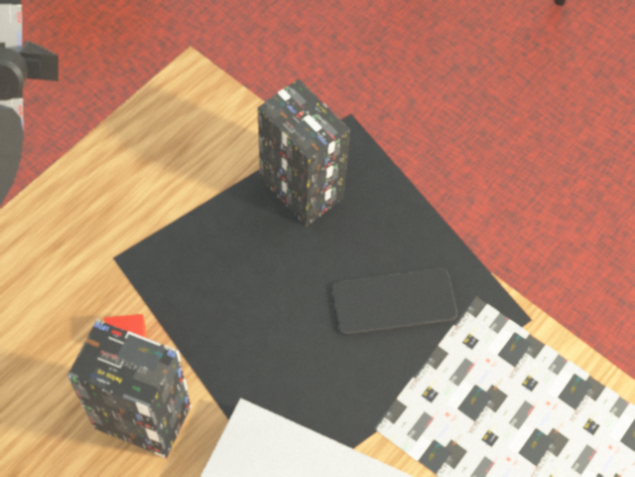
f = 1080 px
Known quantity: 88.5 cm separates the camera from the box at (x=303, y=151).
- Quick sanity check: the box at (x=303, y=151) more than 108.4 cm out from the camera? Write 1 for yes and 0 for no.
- 0
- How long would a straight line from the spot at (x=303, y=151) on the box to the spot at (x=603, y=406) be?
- Around 33.3 cm
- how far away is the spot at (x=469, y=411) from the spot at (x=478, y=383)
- Around 2.7 cm
